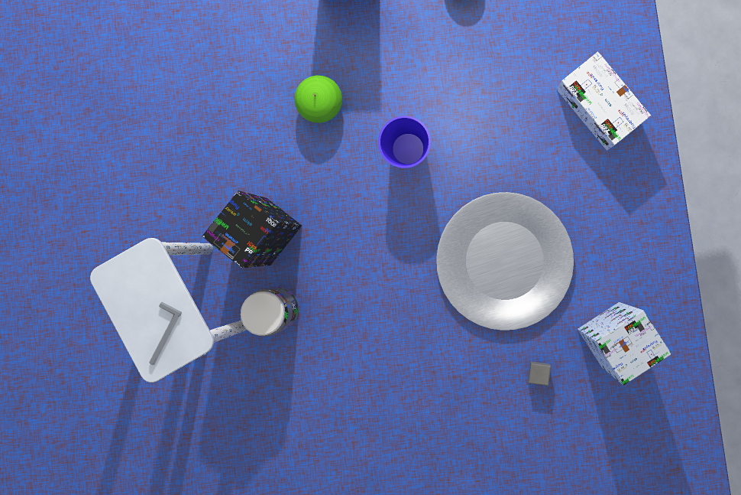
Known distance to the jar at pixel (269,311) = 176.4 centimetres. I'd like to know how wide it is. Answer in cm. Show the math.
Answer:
Distance ≈ 176.4 cm, as given
Endpoints: (262, 289), (276, 332)
Span in pixels = √((276 − 262)² + (332 − 289)²) = 45 px
Focal length ≈ 950 px
True span = distance × span in pixels ÷ focal length = 176.4 × 45 ÷ 950 = 8.4 cm
